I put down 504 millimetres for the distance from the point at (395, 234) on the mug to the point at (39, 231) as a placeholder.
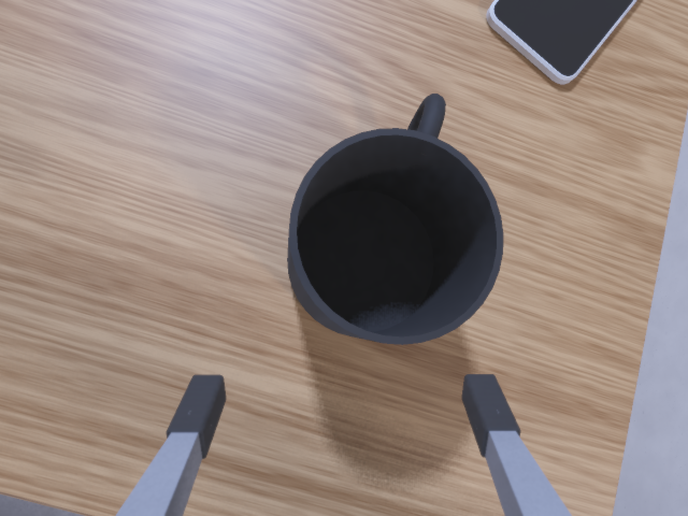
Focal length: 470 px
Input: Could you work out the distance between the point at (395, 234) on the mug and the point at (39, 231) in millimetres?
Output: about 193 millimetres
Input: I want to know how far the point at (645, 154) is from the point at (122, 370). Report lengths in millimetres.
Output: about 345 millimetres
